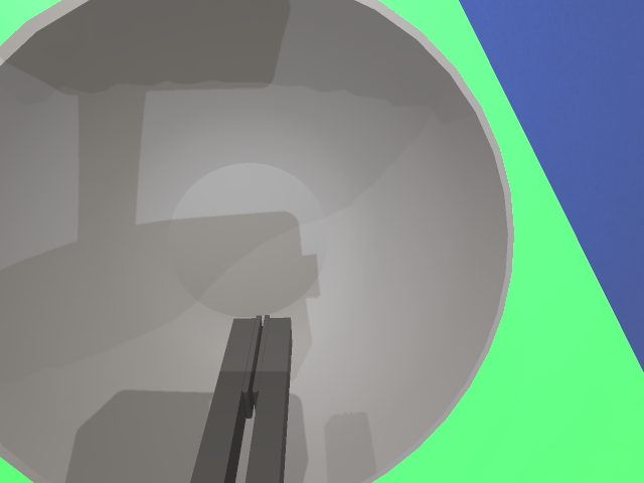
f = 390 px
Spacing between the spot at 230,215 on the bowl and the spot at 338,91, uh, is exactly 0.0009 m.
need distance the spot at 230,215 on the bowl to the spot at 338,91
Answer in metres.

I think there's been a mix-up: it looks like 0.077 m, not 0.0009 m.

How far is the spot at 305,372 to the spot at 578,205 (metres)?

about 1.156 m

